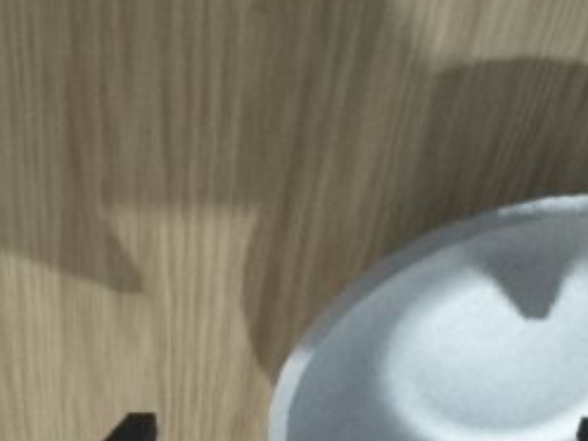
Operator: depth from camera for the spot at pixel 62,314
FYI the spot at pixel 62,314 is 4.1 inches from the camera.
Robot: 4.1 inches
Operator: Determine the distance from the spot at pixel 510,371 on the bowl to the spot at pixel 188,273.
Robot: 2.2 inches
